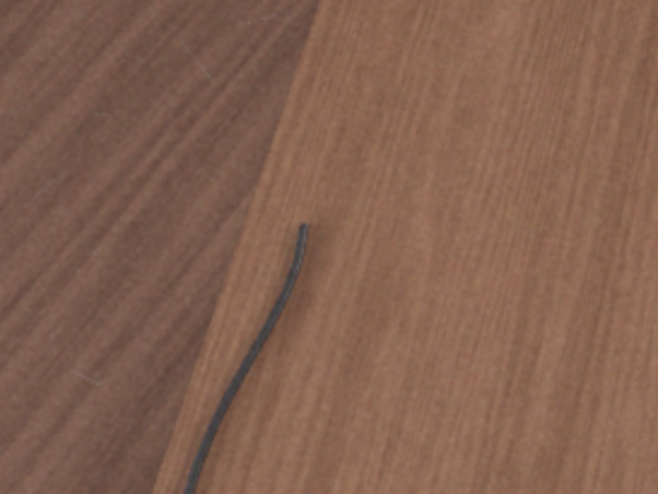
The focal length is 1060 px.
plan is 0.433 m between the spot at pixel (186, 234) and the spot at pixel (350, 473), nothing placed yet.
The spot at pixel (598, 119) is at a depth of 0.413 m.
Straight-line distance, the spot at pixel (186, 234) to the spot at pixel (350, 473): 0.113 m.
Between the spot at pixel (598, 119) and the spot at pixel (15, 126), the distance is 0.234 m.
